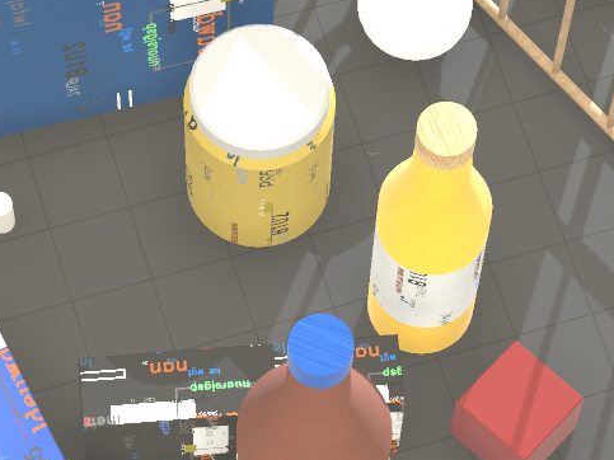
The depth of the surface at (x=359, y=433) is 4.6 ft.
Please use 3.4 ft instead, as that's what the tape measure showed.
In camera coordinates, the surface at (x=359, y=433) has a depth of 3.4 ft.
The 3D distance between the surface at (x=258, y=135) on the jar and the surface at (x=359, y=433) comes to 0.5 ft.
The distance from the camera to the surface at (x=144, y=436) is 3.8 ft.
